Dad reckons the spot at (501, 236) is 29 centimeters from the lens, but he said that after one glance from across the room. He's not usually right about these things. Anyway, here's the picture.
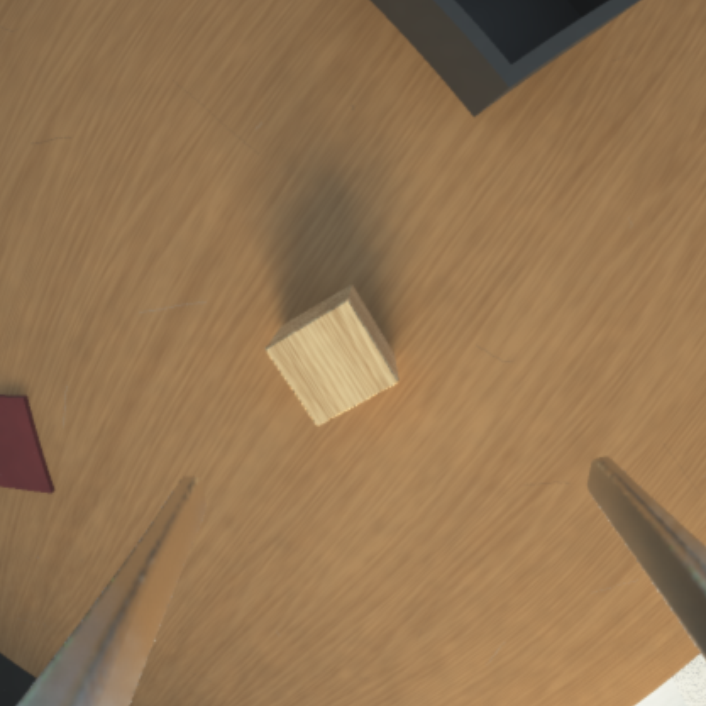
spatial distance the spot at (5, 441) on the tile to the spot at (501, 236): 37.6 centimeters
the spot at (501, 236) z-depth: 25.9 centimeters
